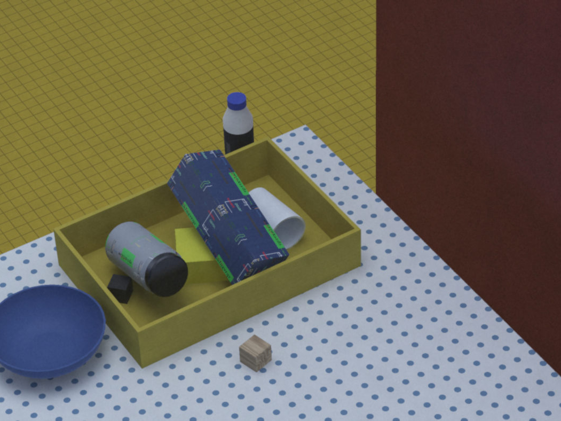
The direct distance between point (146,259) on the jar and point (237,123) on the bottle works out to 1.1 ft.
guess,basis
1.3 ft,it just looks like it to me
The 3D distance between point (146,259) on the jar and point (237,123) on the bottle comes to 1.1 ft.
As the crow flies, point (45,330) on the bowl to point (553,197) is 2.5 ft.
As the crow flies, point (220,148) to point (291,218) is 4 ft.
